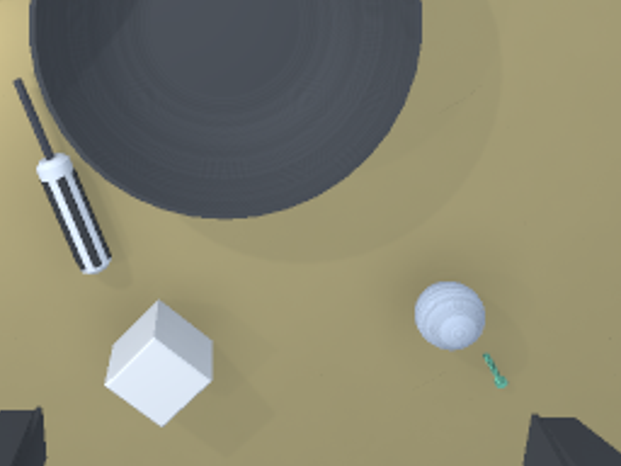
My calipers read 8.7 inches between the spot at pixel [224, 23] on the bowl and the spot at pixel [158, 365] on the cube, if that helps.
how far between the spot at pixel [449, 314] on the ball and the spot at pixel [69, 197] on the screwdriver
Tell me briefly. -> 10 inches
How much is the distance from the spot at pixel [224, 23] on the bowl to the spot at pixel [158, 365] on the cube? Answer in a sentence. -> I get 8.7 inches.
